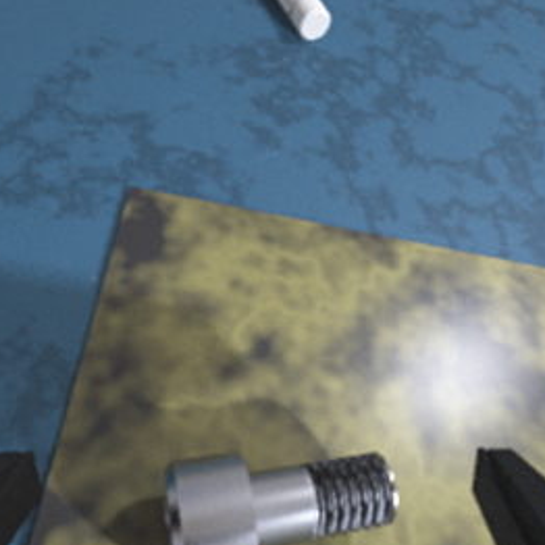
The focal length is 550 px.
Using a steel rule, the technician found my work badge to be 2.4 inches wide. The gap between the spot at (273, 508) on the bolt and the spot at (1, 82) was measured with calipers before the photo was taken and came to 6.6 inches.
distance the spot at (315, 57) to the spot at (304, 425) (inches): 6.5
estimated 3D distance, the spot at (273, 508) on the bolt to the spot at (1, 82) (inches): 6.6
